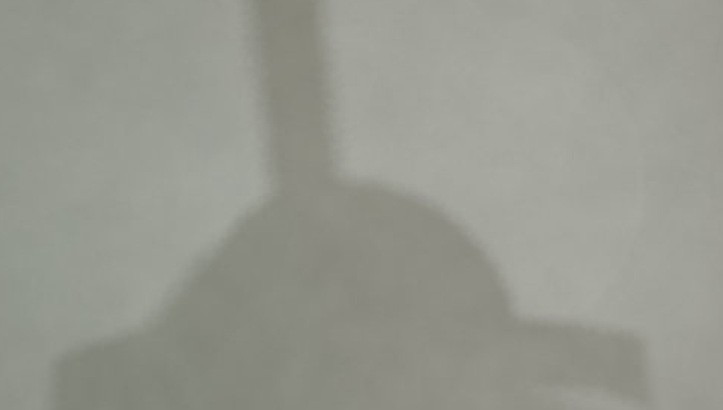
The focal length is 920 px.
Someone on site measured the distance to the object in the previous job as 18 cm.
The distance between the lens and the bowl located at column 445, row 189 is 19.9 cm.
